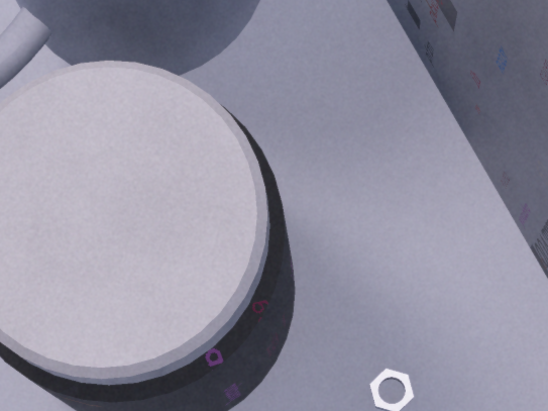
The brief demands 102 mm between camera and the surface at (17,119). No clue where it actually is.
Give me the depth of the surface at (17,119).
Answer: 370 mm
